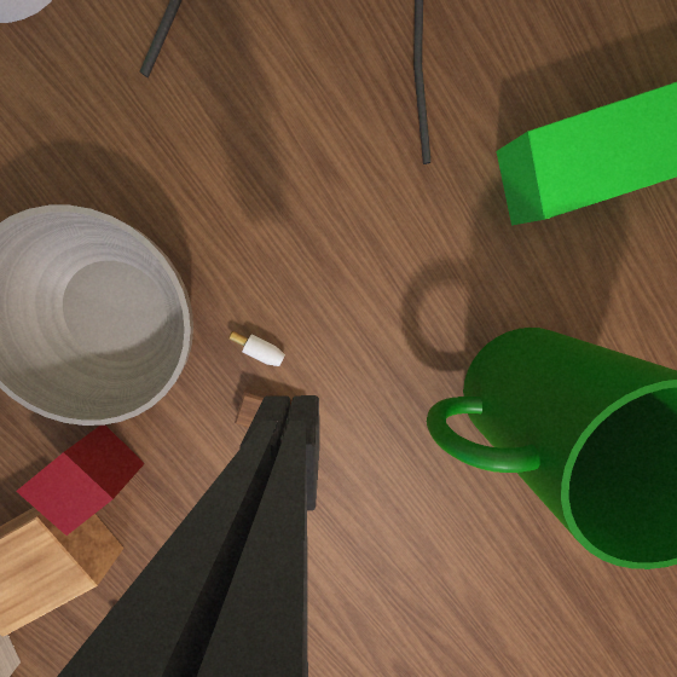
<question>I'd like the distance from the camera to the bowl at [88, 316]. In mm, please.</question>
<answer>Approx. 217mm.</answer>
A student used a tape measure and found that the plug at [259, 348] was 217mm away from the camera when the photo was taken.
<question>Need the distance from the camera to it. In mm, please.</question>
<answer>217mm.</answer>
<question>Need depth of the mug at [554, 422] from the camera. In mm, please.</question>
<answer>Approx. 150mm.</answer>
